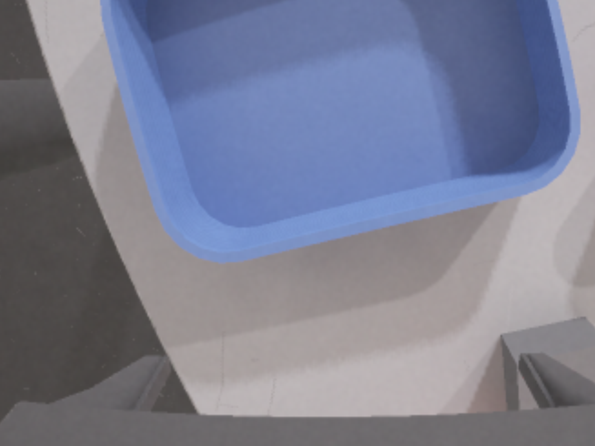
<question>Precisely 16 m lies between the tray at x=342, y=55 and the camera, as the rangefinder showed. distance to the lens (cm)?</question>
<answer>I think there's been a mix-up: it looks like 16.4 centimeters, not 16 m.</answer>
